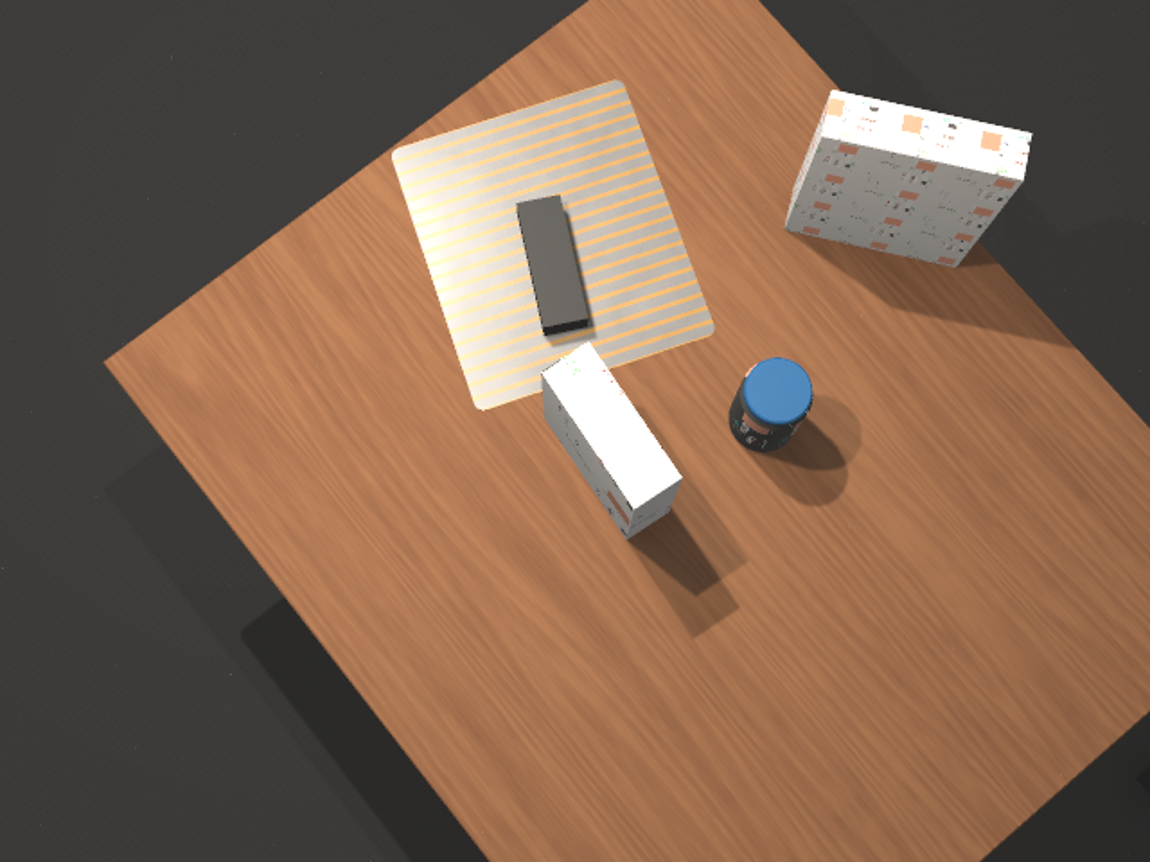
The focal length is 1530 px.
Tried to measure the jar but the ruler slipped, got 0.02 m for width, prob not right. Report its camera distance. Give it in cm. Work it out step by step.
Real size ≈ 7.7 cm
Endpoints: (738, 388), (802, 420)
Size in pixels = √((802 − 738)² + (420 − 388)²) = 72 px
Distance = focal length × real size / size in pixels = 1530 × 7.7 / 72 = 163.6 cm
